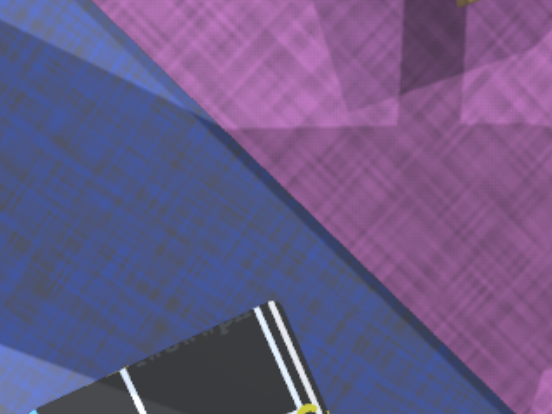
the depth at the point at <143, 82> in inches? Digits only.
9.7
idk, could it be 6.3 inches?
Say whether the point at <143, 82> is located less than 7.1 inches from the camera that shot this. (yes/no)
No.
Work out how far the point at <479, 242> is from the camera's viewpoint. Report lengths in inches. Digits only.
10.5
